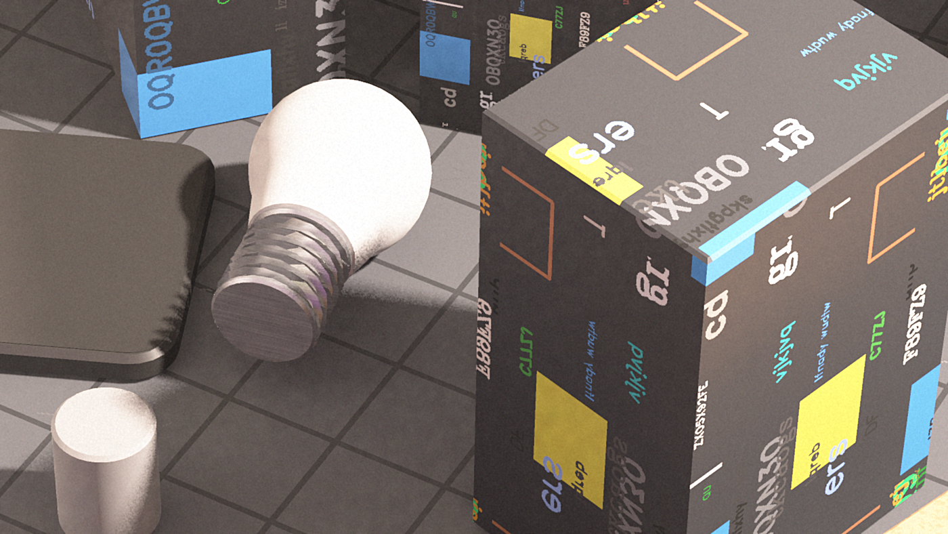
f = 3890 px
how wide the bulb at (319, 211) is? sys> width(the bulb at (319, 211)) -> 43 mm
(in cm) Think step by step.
Actual span = 4.3 cm, as given
Answer: 4.3 cm
